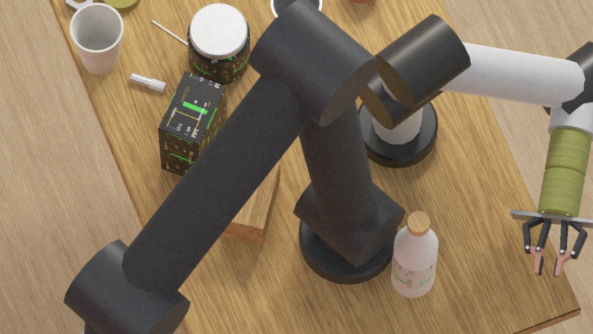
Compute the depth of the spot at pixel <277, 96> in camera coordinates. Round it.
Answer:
4.2 m
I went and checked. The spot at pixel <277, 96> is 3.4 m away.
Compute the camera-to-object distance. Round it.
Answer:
3.4 m
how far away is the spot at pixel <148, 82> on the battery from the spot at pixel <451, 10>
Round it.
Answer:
0.7 m
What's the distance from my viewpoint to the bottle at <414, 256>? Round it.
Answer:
3.9 m
